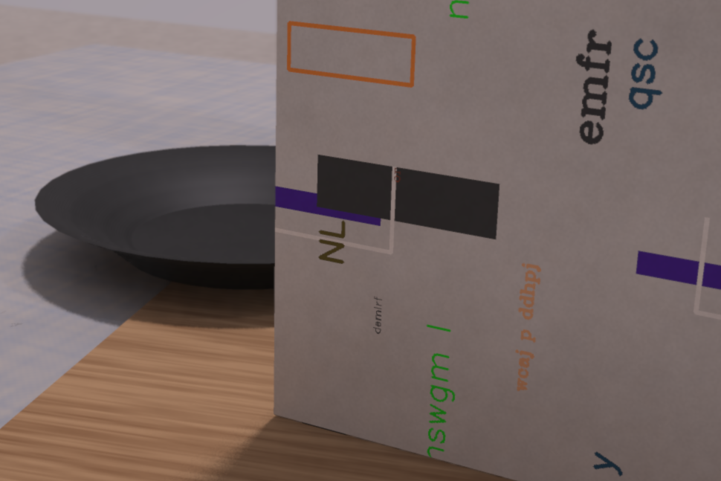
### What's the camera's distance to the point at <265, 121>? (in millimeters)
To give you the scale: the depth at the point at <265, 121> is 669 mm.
669 mm

